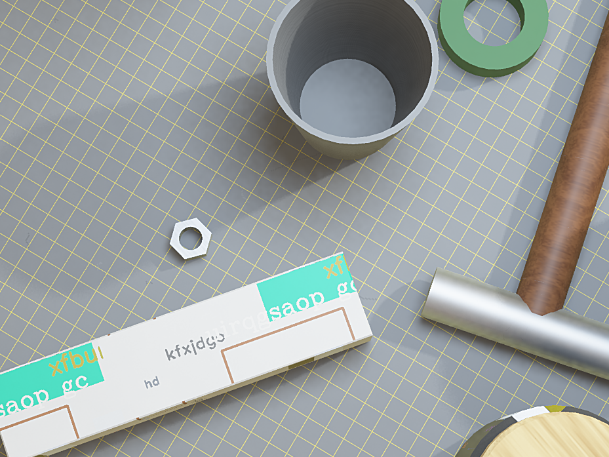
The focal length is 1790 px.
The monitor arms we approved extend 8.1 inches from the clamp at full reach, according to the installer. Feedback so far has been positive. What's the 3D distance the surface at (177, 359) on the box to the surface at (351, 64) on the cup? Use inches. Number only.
7.2

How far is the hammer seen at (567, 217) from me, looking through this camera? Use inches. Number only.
35.7

